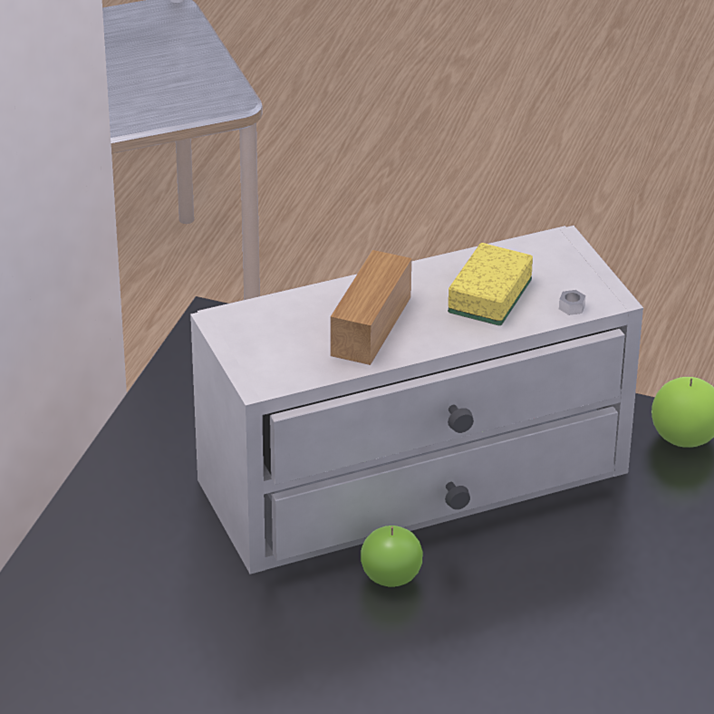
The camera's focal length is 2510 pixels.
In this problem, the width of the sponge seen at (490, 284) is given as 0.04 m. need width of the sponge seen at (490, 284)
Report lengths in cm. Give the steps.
Actual size ≈ 4.0 cm (as stated)
There's nothing to calculate: the width is 4.0 cm.
